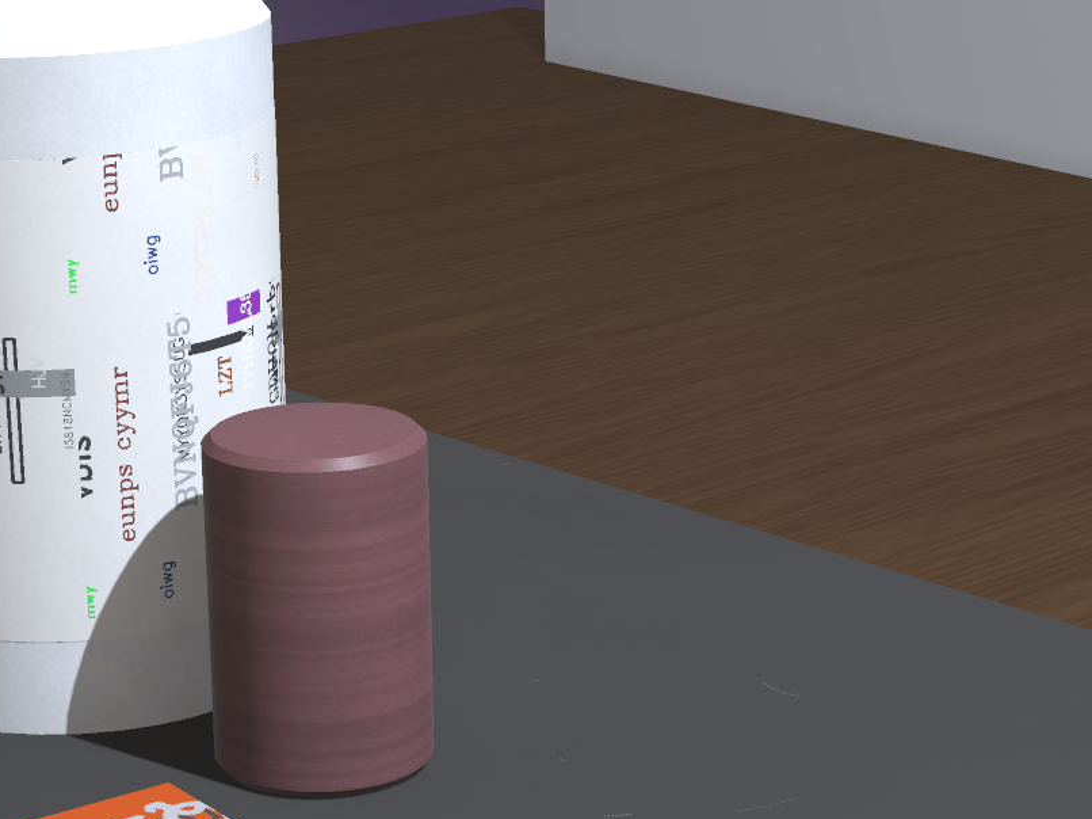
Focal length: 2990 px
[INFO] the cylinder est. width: 3.2 centimeters
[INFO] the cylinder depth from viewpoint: 41.7 centimeters
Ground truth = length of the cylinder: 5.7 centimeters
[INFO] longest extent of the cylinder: 5.7 centimeters
